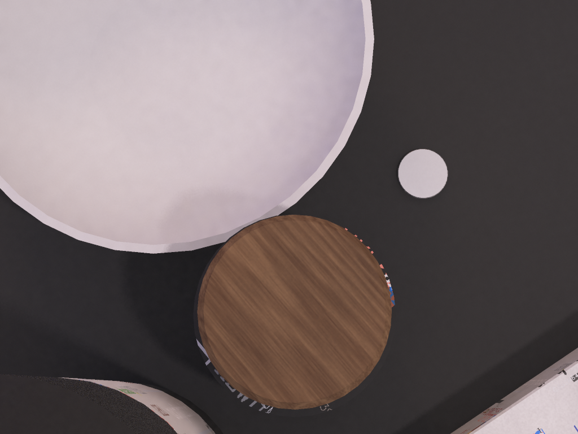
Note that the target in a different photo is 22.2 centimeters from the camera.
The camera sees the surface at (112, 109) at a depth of 51.4 centimeters.
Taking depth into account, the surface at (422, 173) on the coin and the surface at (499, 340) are 6.9 centimeters apart.
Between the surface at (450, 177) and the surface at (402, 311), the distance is 5.4 centimeters.
